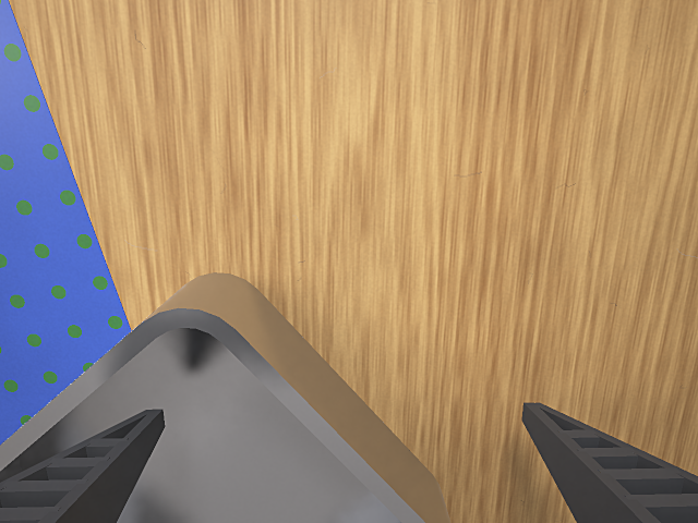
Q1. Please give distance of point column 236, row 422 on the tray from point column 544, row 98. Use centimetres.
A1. About 12 cm apart.

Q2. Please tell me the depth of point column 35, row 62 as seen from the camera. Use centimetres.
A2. Its depth is about 11 cm.

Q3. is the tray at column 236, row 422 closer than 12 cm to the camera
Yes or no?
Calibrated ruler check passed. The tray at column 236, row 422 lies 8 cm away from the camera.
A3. Yes.

